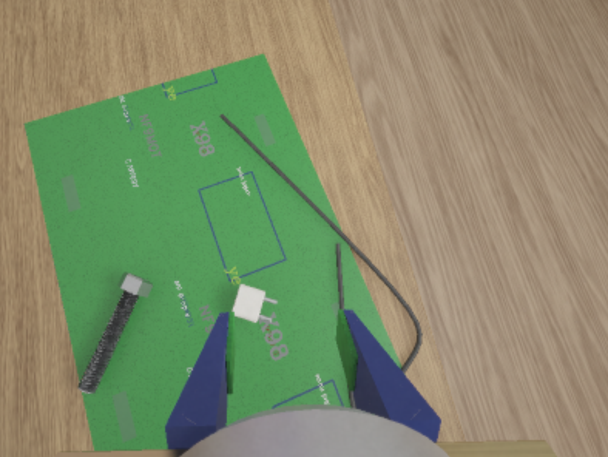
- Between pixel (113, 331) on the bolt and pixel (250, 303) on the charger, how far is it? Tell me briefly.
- Somewhere around 0.145 m.
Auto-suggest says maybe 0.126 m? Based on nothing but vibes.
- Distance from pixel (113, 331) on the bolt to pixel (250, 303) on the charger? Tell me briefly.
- 0.145 m or so.
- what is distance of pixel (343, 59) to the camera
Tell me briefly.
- Pixel (343, 59) sits about 0.521 m away.
